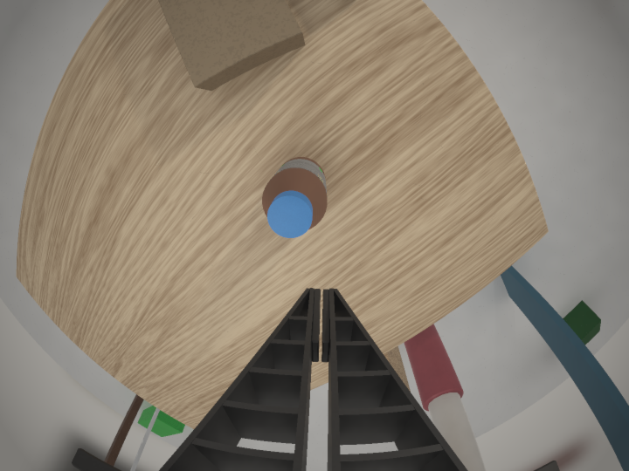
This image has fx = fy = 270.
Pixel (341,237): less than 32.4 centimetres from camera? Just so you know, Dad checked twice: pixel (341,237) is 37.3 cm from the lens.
No
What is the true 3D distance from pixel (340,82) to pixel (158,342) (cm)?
60.2
